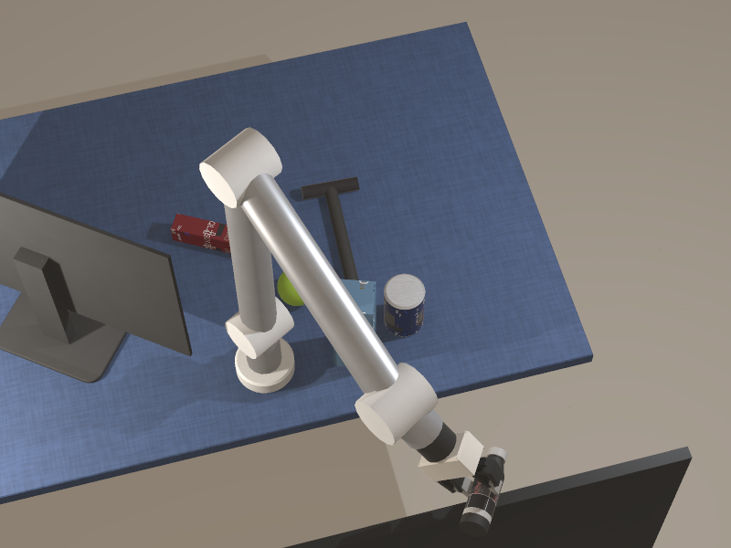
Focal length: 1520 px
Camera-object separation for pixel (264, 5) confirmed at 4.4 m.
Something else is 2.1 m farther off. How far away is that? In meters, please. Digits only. 6.5
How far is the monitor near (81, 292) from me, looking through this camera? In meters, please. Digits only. 2.63
